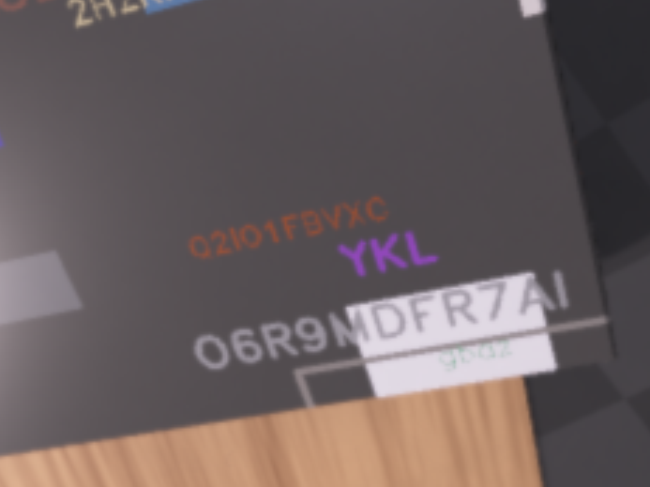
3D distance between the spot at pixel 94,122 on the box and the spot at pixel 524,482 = 14.6 cm
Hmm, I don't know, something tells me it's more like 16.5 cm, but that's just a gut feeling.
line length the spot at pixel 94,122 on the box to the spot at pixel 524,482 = 14.6 cm
